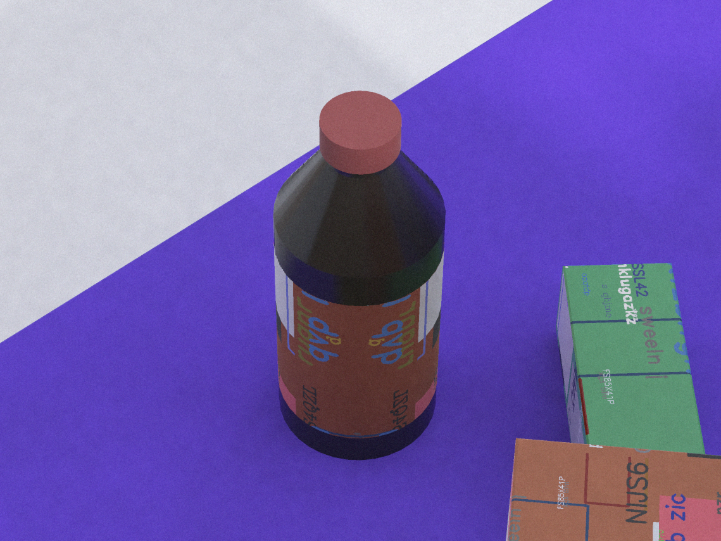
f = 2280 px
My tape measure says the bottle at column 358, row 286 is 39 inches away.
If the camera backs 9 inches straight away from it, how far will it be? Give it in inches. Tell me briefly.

That would be 48 inches.

